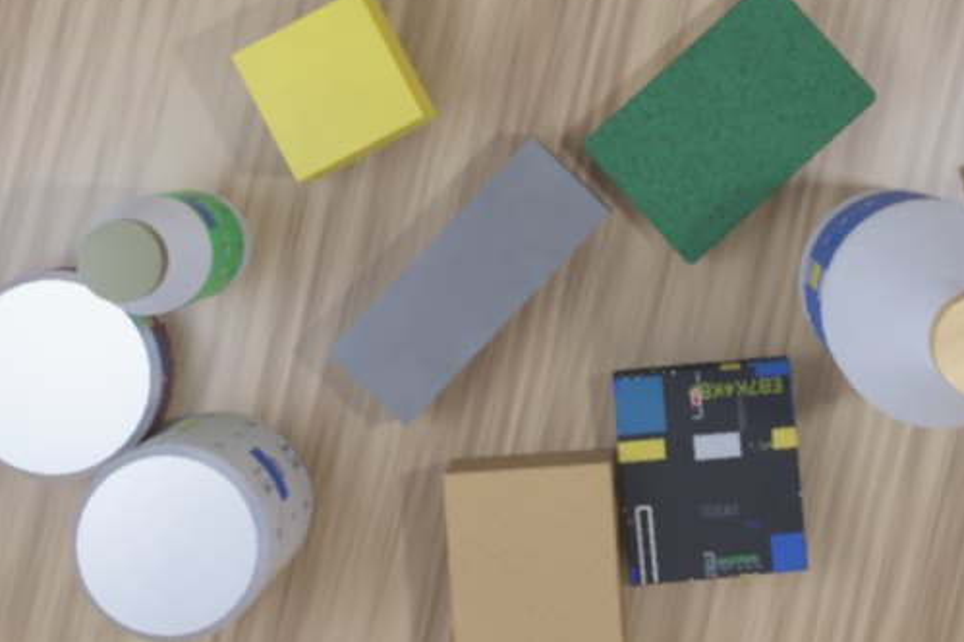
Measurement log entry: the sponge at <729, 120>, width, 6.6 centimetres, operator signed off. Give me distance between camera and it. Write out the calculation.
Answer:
Actual size = 6.6 cm (your figure)
Edge pixels: (674, 59), (784, 181)
Size in the image = √((784 - 674)² + (181 - 59)²) = 164 px
Focal length ≈ 2350 px
Depth = focal length × actual size / size in the image = 2350 × 6.6 / 164 = 94.6 cm
